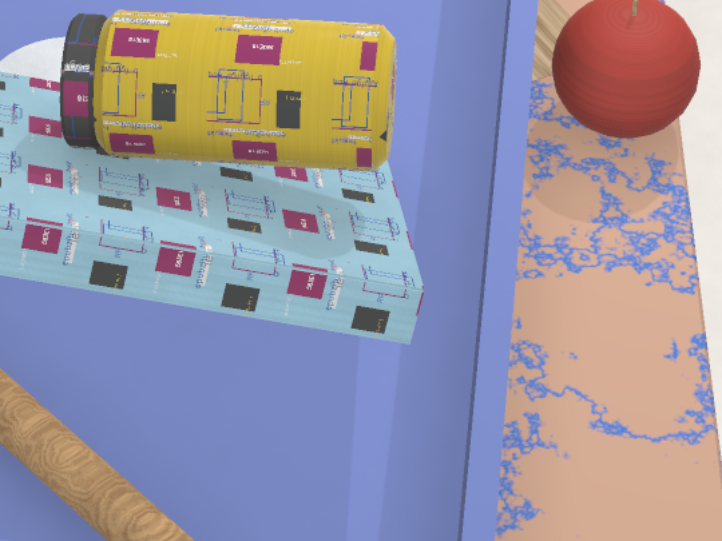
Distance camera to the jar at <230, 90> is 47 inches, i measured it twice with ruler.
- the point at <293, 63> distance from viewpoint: 47 inches
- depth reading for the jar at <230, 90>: 47 inches
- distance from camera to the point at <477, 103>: 55 inches
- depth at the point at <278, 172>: 50 inches
